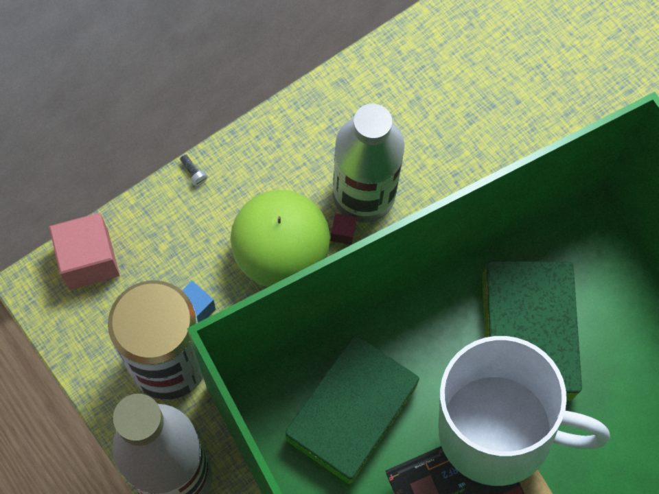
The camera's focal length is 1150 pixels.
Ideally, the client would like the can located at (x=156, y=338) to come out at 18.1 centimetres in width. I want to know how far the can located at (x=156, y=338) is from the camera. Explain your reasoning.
True size ≈ 6.2 cm
Edge pixels: (122, 358), (197, 320)
Size in pixels = √((197 - 122)² + (358 - 320)²) = 84 px
Depth = focal length × true size / size in pixels = 1150 × 6.2 / 84 = 84.9 cm
